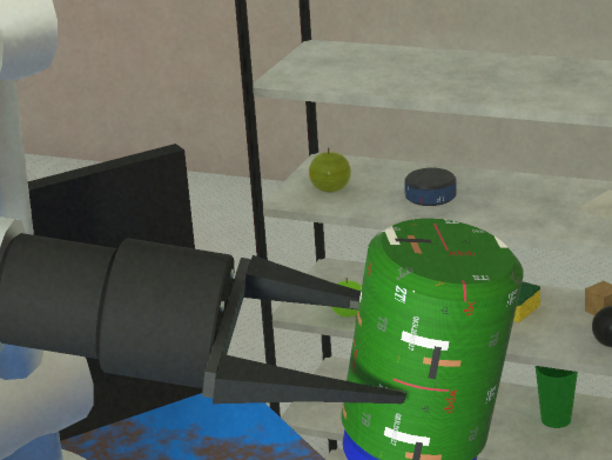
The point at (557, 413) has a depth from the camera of 2.54 m.
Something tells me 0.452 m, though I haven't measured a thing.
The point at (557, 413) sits 2.54 m from the camera.
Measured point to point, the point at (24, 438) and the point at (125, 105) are 3.198 m apart.
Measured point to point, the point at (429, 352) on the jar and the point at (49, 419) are 0.498 m apart.
